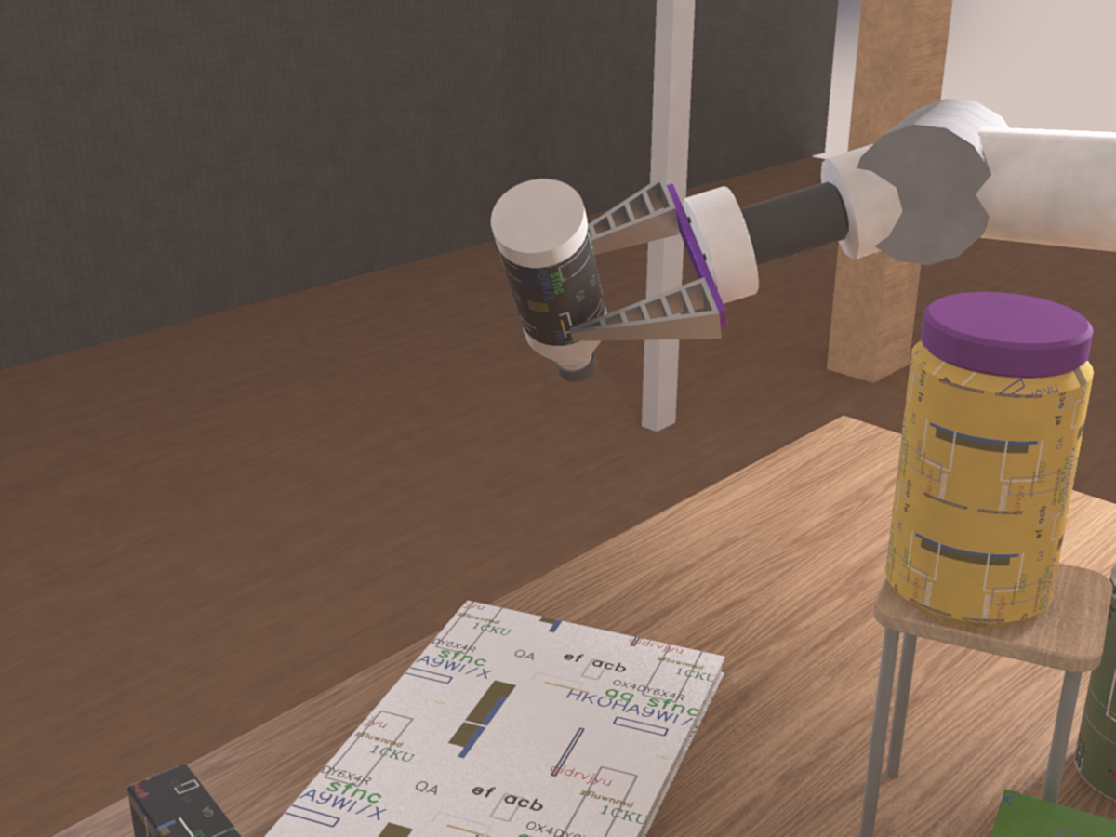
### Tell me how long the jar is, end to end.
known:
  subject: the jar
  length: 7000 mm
7000 mm can't be right. It looks like about 145 mm.

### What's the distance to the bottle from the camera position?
Approx. 852 mm.

